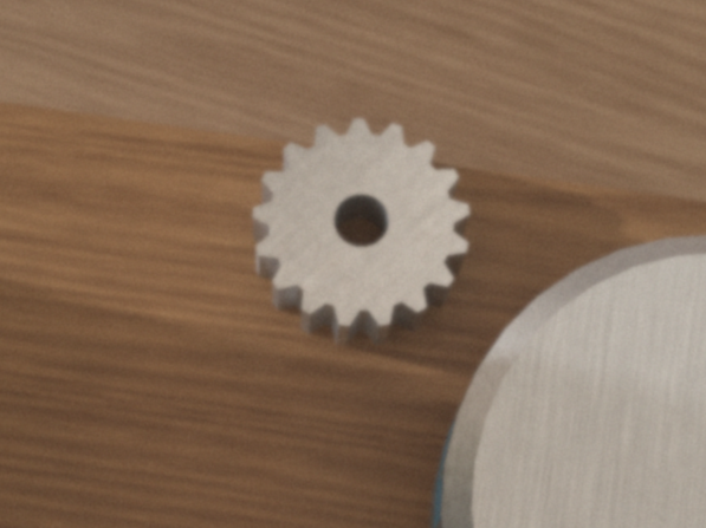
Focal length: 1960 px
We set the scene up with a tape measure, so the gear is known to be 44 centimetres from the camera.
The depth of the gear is 44 centimetres.
